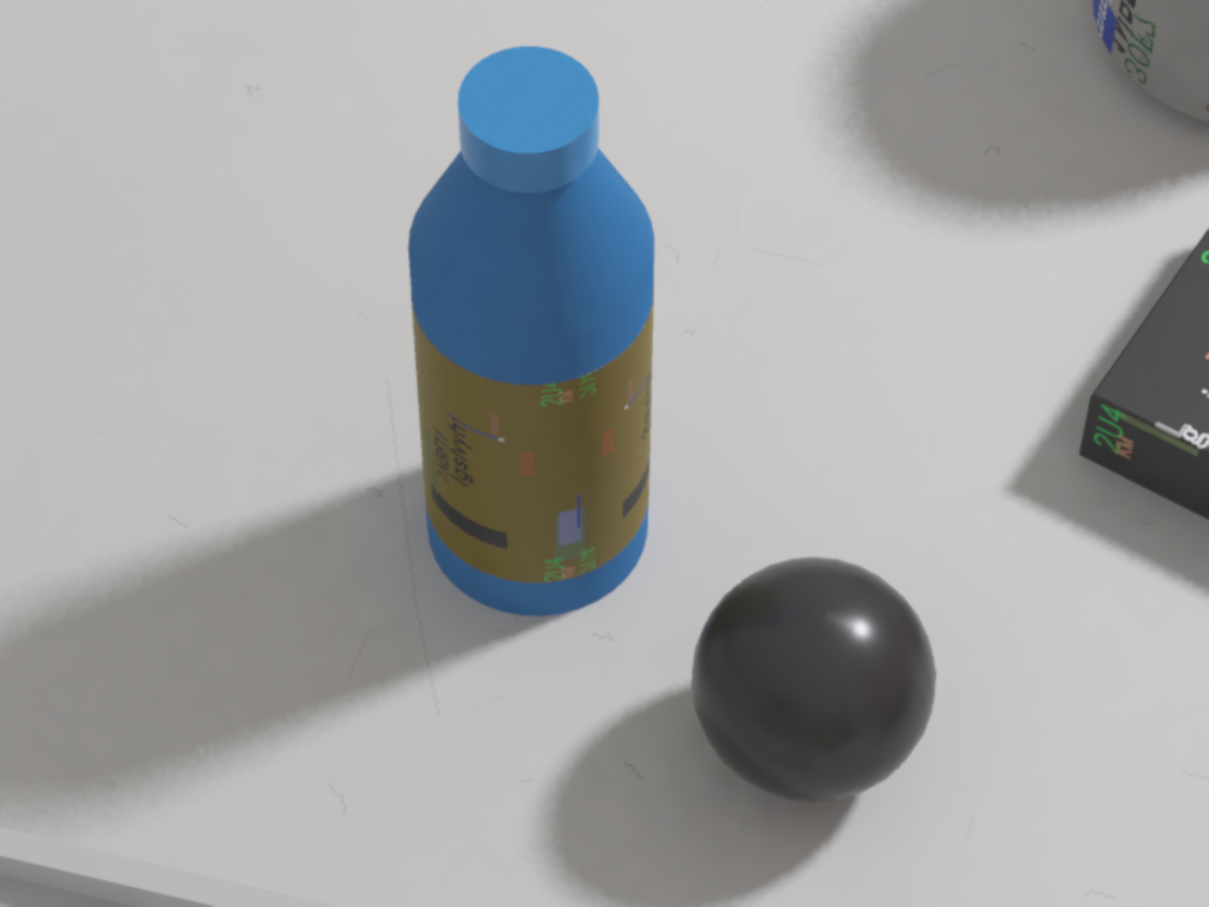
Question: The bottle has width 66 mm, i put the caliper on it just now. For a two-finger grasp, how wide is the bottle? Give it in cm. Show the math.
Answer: Actual size = 6.6 cm (from the question)
No estimate is needed, so the answer is 6.6 cm.
